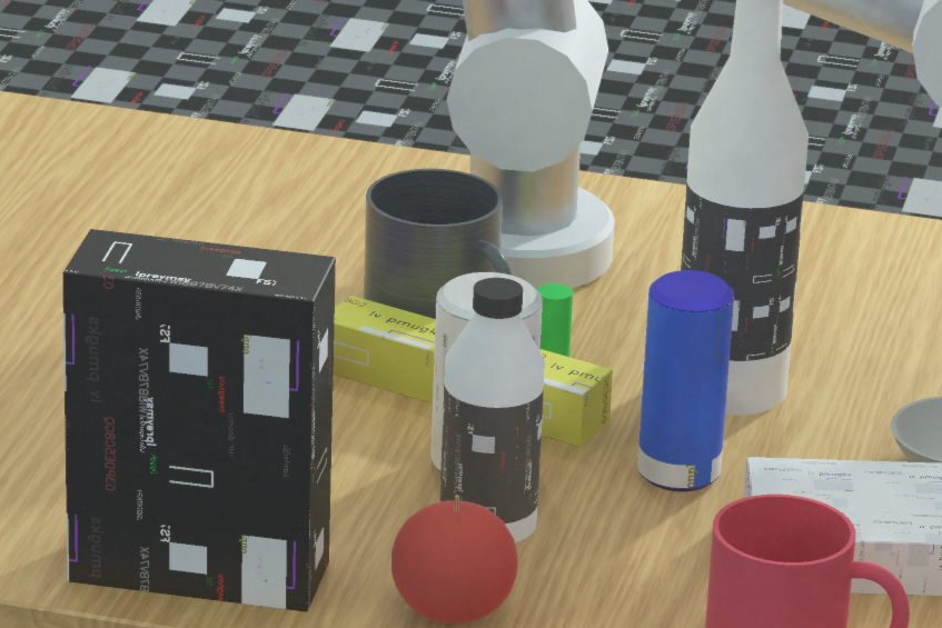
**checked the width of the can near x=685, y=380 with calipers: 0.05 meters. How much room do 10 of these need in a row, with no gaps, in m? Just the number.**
0.5

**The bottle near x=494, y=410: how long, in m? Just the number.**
0.14

